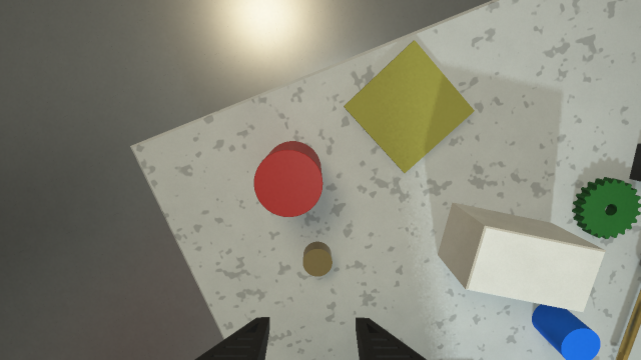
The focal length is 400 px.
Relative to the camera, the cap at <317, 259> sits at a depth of 293 mm.
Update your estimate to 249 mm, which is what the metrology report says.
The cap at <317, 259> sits 249 mm from the camera.
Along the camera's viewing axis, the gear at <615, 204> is 250 mm out.
